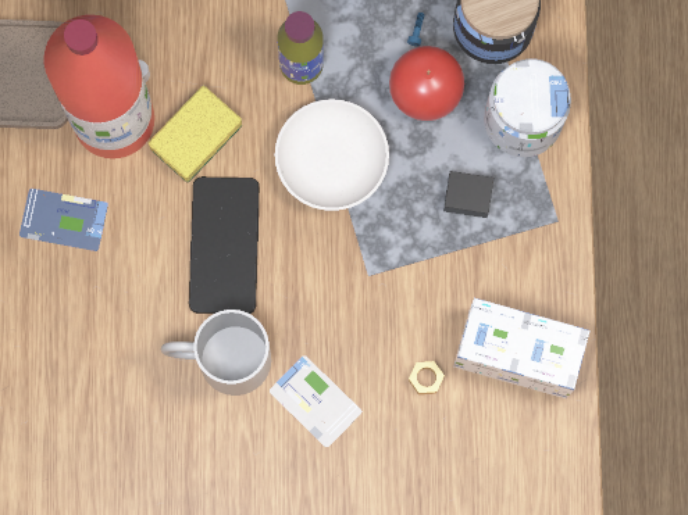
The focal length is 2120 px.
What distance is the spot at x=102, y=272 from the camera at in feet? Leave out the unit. 7.3
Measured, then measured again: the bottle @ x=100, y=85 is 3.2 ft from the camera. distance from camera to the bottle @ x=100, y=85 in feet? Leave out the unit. 3.2
